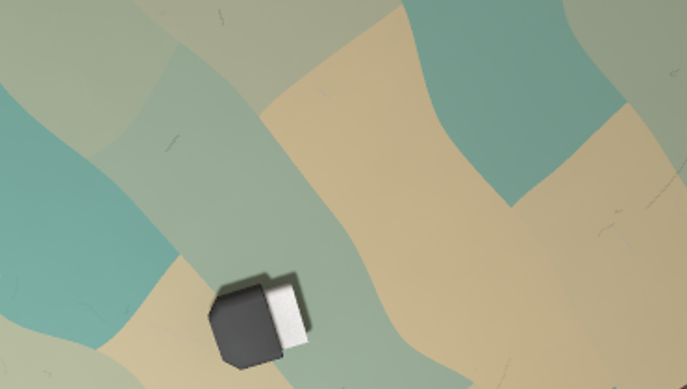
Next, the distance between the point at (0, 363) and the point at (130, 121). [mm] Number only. 118
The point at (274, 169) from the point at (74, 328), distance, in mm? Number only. 106
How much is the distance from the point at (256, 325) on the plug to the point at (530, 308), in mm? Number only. 118
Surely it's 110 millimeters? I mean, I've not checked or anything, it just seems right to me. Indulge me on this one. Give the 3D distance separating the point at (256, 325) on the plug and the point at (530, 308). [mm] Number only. 118
